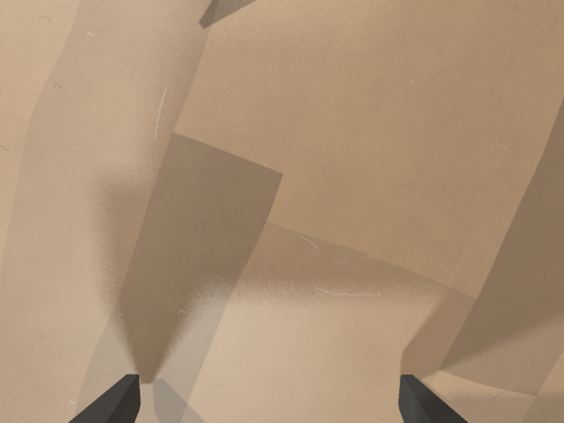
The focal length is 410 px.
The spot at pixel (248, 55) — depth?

107 mm.

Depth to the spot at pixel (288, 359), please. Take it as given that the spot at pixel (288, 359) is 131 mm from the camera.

131 mm.

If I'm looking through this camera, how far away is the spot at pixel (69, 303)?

126 mm.

